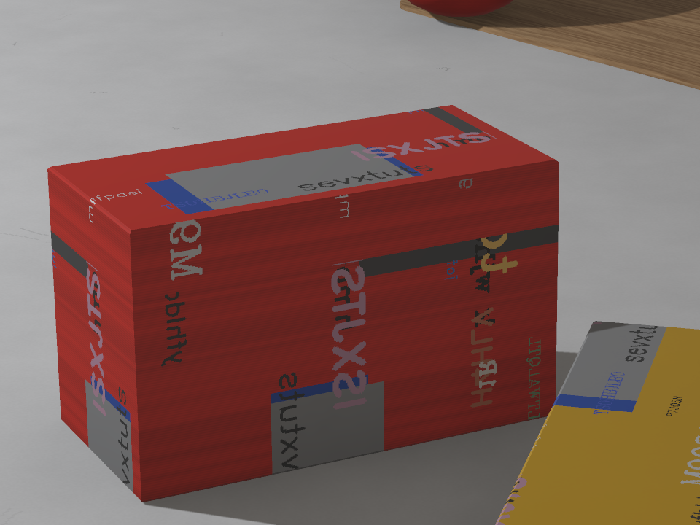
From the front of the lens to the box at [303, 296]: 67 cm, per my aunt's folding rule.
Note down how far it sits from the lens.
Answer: 67 cm
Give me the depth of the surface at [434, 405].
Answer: ~69.9 cm
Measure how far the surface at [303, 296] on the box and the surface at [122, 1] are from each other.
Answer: ~51.5 cm
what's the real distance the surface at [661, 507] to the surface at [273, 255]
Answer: ~13.8 cm
